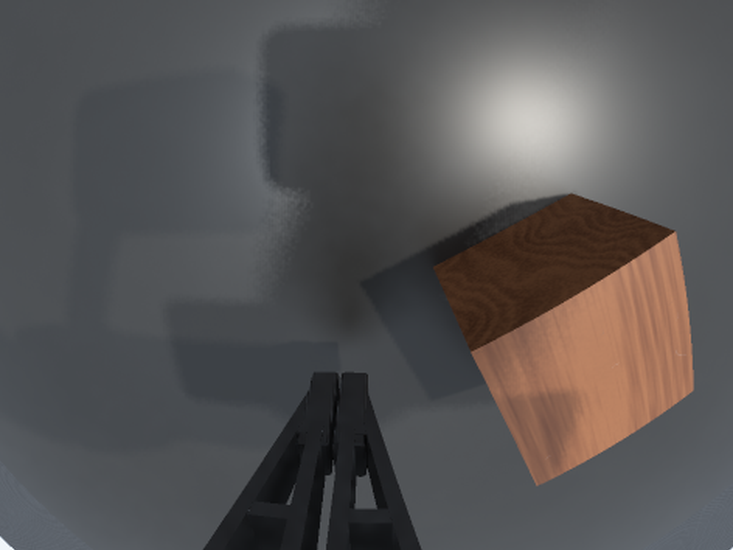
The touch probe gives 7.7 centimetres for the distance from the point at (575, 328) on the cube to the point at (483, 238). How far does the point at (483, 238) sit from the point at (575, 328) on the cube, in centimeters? 7.7 cm
